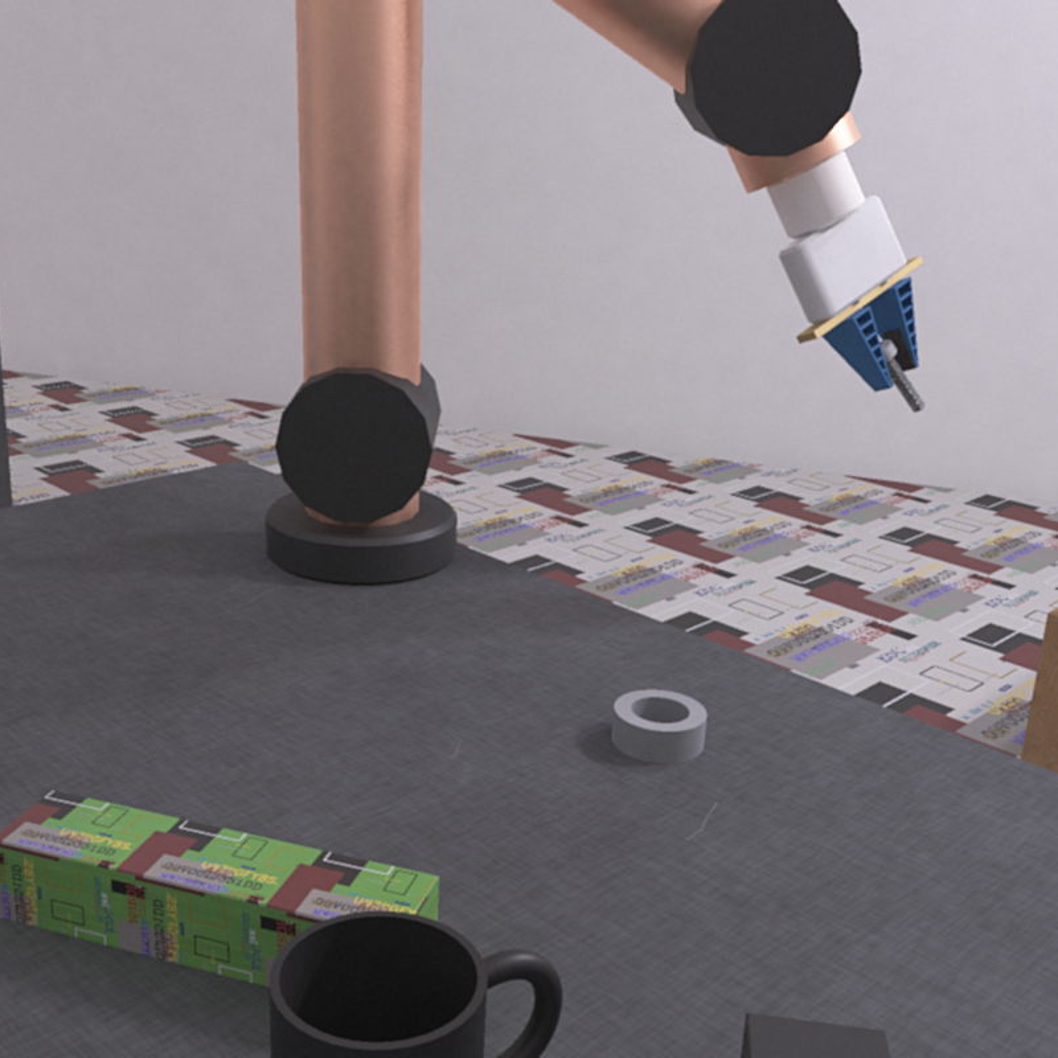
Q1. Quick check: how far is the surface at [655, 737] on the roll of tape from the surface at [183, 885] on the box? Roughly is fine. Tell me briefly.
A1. It's about 28 centimeters.

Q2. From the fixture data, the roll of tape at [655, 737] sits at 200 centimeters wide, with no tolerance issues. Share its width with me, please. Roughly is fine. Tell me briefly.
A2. Roughly 5 centimeters. The 200 centimeters figure must have the wrong number or unit.

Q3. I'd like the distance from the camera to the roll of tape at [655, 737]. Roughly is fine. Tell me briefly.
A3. 72 centimeters.

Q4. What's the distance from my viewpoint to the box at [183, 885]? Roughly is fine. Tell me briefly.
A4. Around 53 centimeters.

